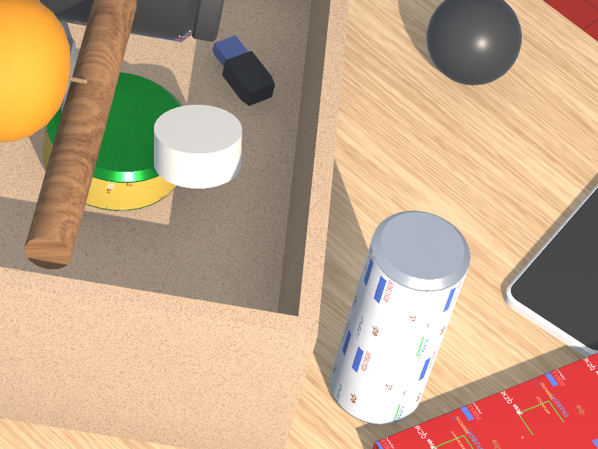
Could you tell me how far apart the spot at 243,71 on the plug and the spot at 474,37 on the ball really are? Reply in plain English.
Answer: A string stretched from the spot at 243,71 on the plug to the spot at 474,37 on the ball would measure 0.14 meters.
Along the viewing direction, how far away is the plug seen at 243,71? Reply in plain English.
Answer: The depth at the plug seen at 243,71 is 1.47 meters.
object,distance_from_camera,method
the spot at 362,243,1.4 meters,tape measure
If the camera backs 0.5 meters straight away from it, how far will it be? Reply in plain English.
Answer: Going by the figure you gave, it's 1.9 meters.
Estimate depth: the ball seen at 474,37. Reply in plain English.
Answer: Along the camera's viewing axis, the ball seen at 474,37 is 1.45 meters out.
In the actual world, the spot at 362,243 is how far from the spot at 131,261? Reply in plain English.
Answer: The direct distance between the spot at 362,243 and the spot at 131,261 works out to 0.14 meters.
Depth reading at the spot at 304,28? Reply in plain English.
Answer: The spot at 304,28 is at a depth of 1.5 meters.
